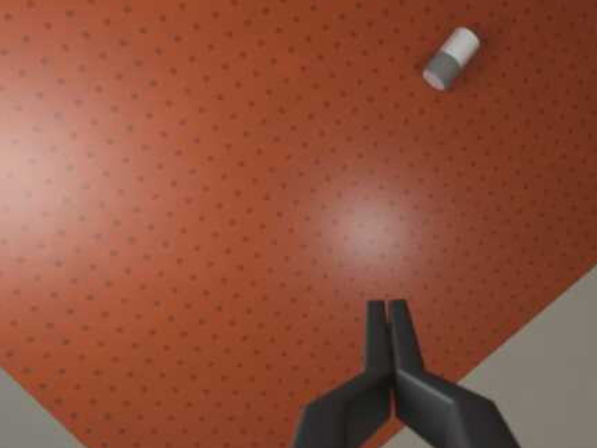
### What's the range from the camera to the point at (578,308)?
132 cm

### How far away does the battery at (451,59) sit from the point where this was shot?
39 cm

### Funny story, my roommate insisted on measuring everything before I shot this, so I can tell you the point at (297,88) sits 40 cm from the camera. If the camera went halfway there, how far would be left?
20 cm

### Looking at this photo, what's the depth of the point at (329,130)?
41 cm

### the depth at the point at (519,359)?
132 cm

